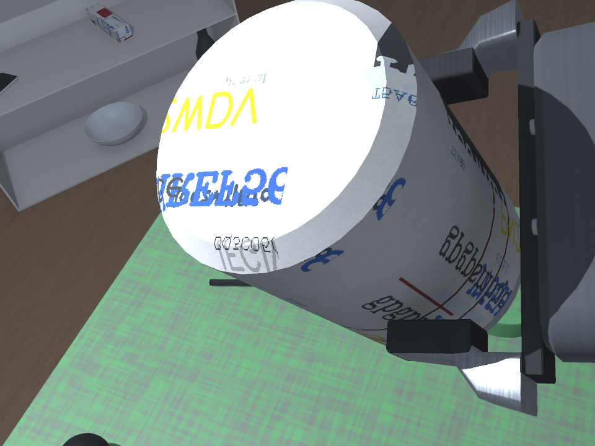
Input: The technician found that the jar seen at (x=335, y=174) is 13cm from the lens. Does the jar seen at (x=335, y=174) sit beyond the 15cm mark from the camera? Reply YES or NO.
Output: NO
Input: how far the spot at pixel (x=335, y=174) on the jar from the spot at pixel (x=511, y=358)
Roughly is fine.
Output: 6cm
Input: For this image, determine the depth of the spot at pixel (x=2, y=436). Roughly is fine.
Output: 116cm
